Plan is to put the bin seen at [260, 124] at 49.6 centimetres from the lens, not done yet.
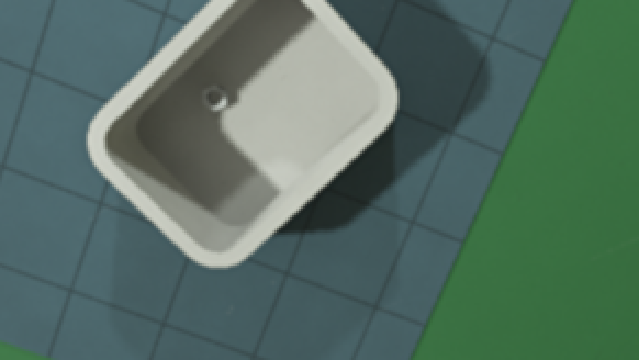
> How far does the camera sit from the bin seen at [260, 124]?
About 43.1 centimetres.
